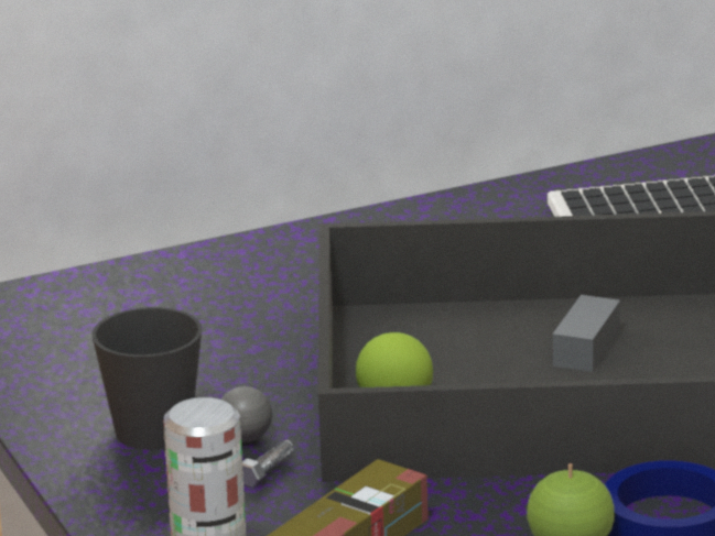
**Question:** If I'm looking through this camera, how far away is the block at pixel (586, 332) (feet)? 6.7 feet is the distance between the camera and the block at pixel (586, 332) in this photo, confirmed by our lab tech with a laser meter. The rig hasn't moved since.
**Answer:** It's 6.7 feet.

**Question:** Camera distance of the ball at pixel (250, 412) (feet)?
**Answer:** Depth: 6.4 feet.

